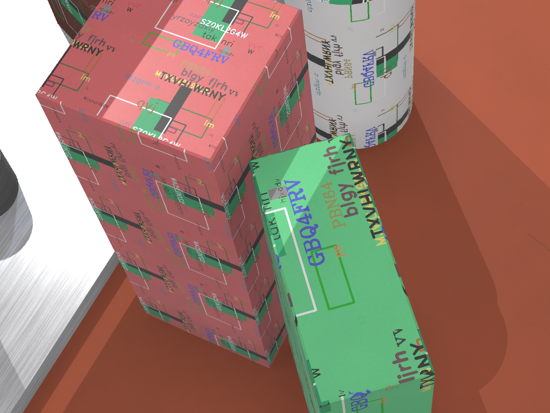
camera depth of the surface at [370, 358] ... 34 centimeters
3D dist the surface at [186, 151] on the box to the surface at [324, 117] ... 21 centimeters
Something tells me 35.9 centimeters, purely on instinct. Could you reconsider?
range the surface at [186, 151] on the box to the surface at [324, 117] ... 21 centimeters
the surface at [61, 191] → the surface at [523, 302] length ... 25.1 centimeters
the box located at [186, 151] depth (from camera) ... 35.9 centimeters
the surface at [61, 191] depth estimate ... 57.7 centimeters
